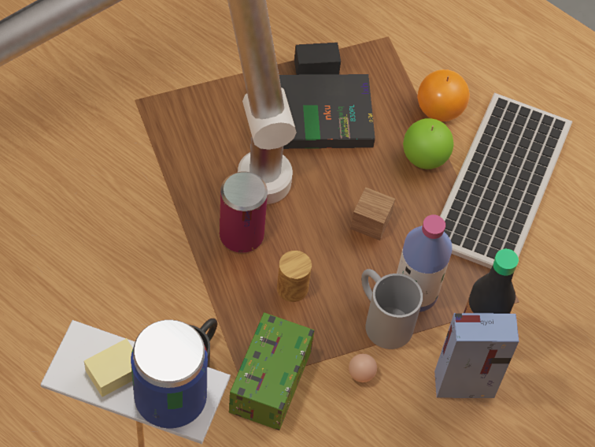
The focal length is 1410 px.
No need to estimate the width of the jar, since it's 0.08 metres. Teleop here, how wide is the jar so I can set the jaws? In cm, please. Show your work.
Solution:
Real size ≈ 8.0 cm (given)
Answer: 8.0 cm
